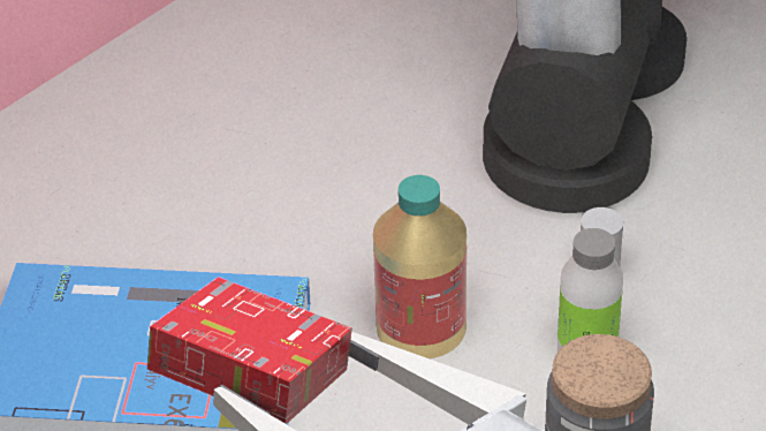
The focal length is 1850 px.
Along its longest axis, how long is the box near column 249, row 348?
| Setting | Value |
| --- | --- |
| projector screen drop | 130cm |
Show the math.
Distance from the camera ≈ 99.7 cm
Edge pixels: (163, 316), (332, 381)
Size in pixels = √((332 - 163)² + (381 - 316)²) = 181 px
Physical size = distance from the camera × size in pixels / focal length = 99.7 × 181 / 1850 = 9.8 cm
